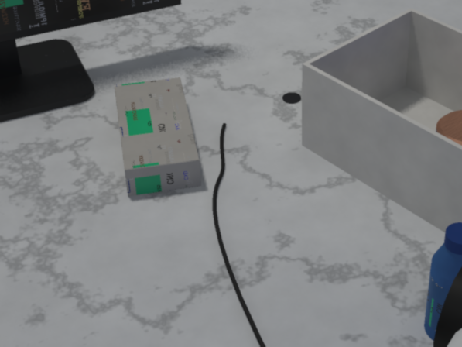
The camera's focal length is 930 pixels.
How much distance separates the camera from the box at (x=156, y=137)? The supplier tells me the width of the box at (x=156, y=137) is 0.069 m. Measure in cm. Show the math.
Real size ≈ 6.9 cm (from the question)
Endpoints: (121, 140), (192, 131)
Size in the image = √((192 - 121)² + (140 - 131)²) = 72 px
Depth = focal length · real size / size in the image = 930 · 6.9 / 72 = 89.1 cm
